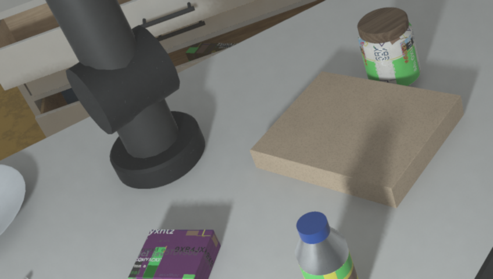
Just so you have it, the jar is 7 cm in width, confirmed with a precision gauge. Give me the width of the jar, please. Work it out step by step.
Real size ≈ 7.0 cm (as stated)
So the width is 7.0 cm.
